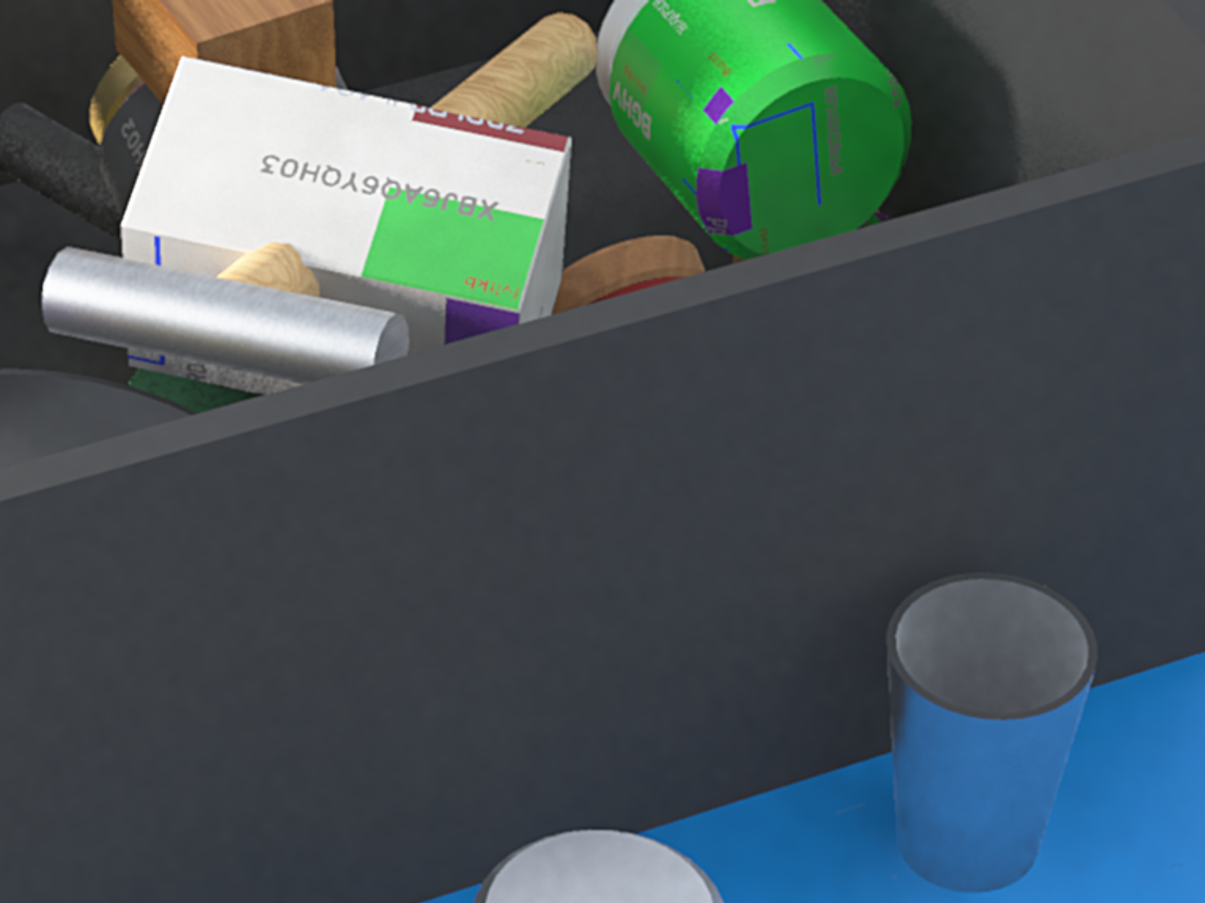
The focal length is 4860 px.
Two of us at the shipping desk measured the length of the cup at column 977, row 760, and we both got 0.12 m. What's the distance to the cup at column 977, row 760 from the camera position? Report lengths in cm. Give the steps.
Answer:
Physical size = 12.0 cm (from the question)
Opposite edges: (992, 573), (992, 889)
Apparent size = 889 - 573 = 316 px
Distance = focal length × physical size / apparent size = 4860 × 12.0 / 316 = 184.6 cm
